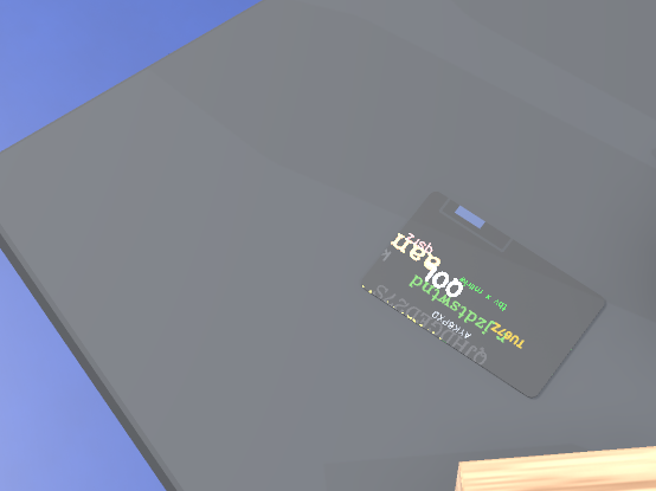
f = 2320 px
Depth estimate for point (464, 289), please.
946 millimetres
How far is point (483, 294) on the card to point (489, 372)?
34 millimetres
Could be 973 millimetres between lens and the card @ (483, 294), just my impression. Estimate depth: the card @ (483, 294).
945 millimetres
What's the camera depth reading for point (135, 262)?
952 millimetres
